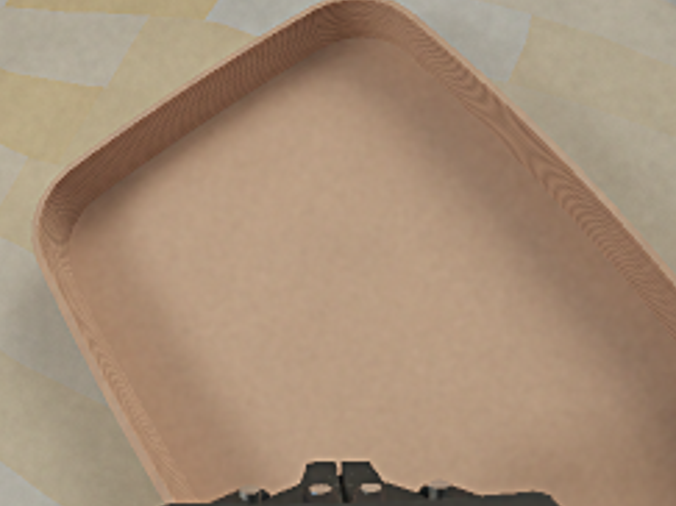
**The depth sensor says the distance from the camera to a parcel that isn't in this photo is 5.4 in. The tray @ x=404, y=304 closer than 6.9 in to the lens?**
no

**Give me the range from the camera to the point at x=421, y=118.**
9.3 in

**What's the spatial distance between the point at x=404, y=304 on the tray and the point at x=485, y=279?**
1.2 in

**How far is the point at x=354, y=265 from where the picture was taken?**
8.5 in

